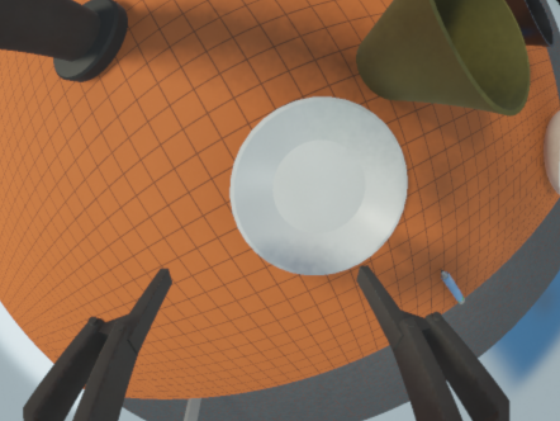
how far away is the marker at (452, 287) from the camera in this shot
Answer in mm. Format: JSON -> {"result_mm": 232}
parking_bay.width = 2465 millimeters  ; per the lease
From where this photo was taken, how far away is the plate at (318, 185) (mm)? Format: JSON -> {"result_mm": 183}
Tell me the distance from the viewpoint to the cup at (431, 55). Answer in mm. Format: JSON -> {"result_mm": 67}
